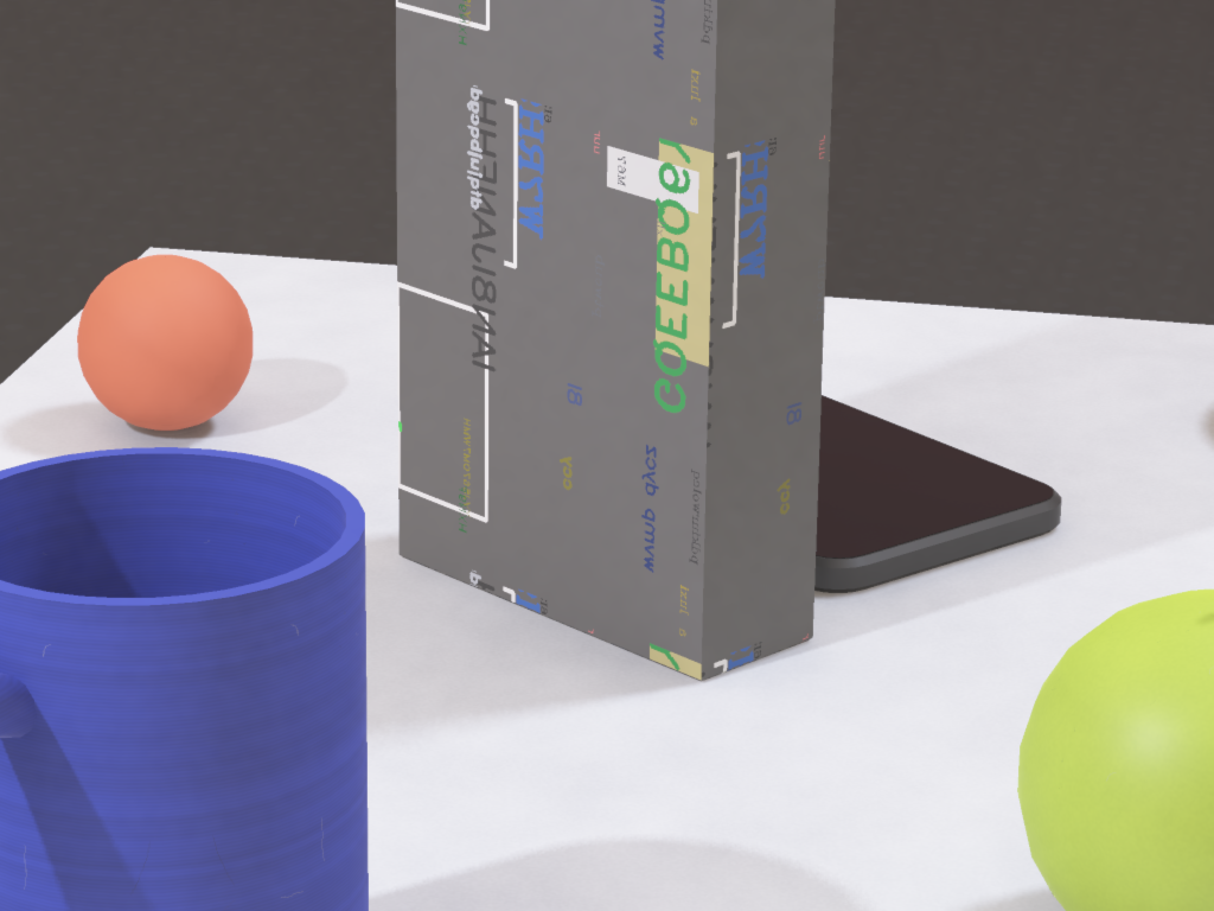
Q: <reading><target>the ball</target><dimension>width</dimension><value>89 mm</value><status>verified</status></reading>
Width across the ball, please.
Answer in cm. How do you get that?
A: Physical size = 8.9 cm (given)
Answer: 8.9 cm
